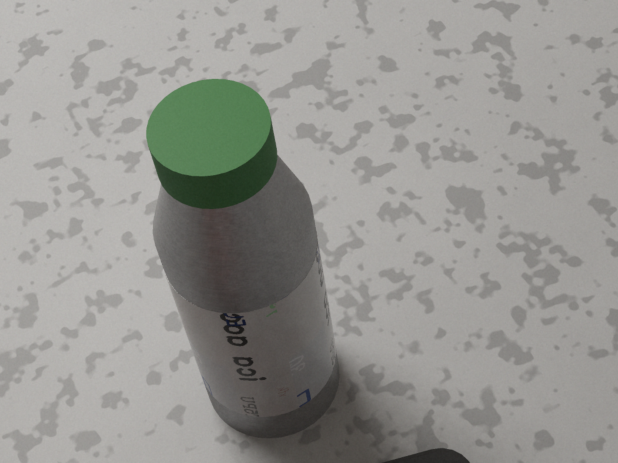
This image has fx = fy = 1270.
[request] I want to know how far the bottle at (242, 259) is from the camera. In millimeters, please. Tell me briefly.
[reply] The camera depth at the bottle at (242, 259) is 316 mm.
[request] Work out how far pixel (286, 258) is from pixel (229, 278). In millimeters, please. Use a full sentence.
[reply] A straight line from pixel (286, 258) to pixel (229, 278) would be 16 mm long.
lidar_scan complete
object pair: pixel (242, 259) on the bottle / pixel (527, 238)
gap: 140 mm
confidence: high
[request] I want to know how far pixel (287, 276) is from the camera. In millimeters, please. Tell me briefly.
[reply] Measured from the camera, pixel (287, 276) is 324 mm away.
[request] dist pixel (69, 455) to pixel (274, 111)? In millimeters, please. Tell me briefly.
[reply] Straight-line distance, pixel (69, 455) to pixel (274, 111): 147 mm.
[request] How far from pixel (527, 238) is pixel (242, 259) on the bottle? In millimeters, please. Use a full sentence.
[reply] The distance from pixel (242, 259) on the bottle to pixel (527, 238) is 140 mm.
